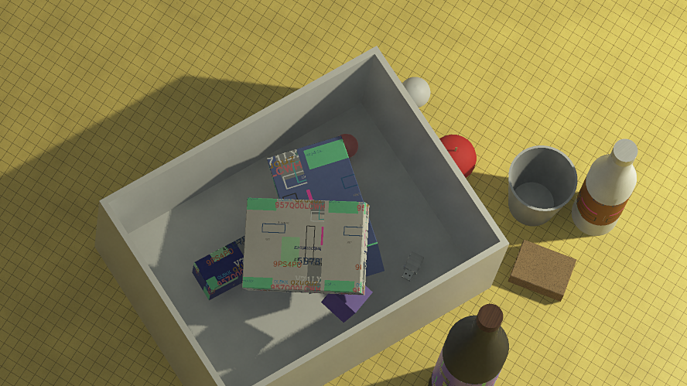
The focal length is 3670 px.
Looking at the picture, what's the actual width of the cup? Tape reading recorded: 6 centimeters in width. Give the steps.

Actual span = 6.0 cm (as stated)
There's nothing to calculate: the width is 6.0 cm.
